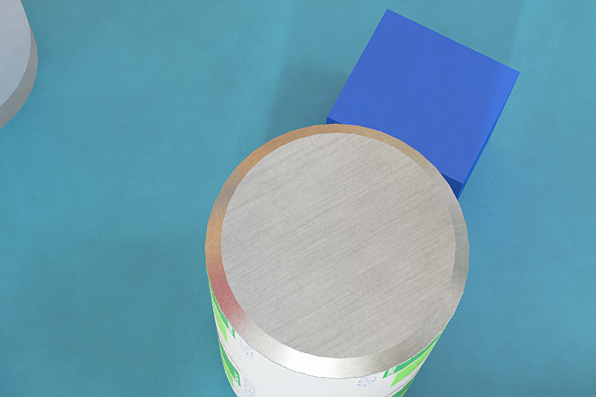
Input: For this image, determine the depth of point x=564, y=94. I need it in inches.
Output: 18.4 in.
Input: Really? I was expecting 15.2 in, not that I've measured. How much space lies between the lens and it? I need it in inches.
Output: 18.4 in.
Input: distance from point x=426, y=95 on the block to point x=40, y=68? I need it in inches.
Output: 5.8 in.
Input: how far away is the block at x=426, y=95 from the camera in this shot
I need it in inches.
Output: 15.9 in.
